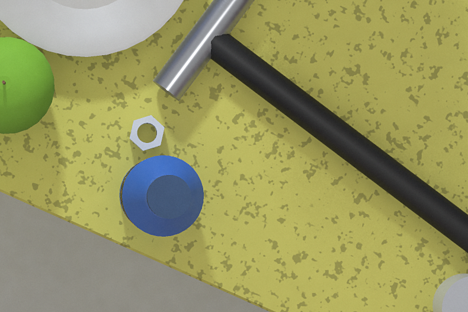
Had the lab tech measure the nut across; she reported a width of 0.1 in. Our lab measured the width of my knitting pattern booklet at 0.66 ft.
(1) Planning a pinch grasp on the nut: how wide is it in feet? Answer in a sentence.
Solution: It looks closer to 0.1 ft, so I'd double-check that 0.1 in.
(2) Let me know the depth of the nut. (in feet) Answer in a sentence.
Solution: It's about 4.4 ft away.
